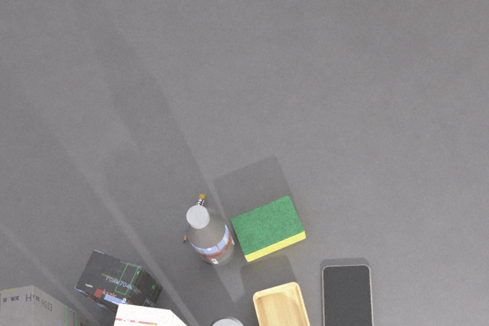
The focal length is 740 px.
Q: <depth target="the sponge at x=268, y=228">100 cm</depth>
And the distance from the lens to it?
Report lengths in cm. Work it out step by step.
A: Depth = 100.0 cm (as stated)
There's nothing to calculate: the depth is 100.0 cm.
